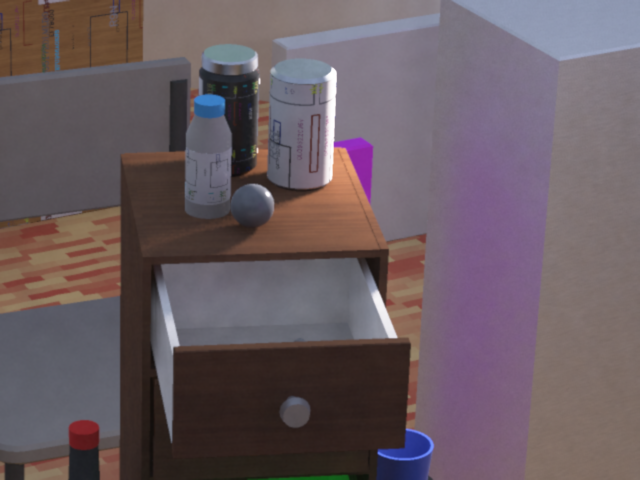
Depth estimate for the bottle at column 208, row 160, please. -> About 7.8 ft.
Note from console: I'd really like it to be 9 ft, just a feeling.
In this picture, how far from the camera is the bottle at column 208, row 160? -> About 7.8 ft.
